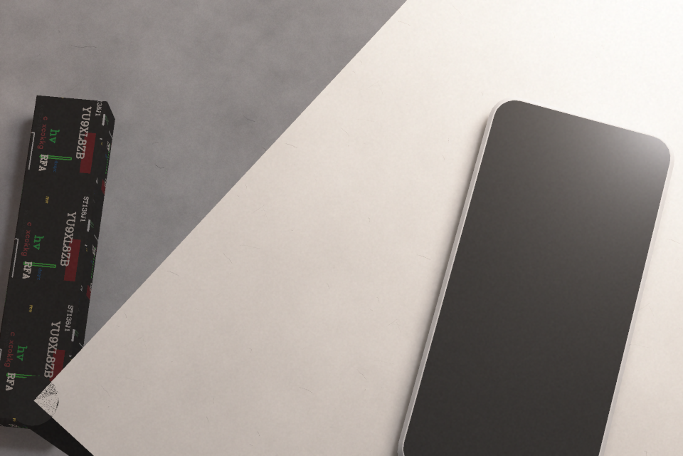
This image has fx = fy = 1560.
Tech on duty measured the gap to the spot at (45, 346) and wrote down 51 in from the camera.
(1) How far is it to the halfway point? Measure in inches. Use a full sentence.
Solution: That comes to 25.5 in.
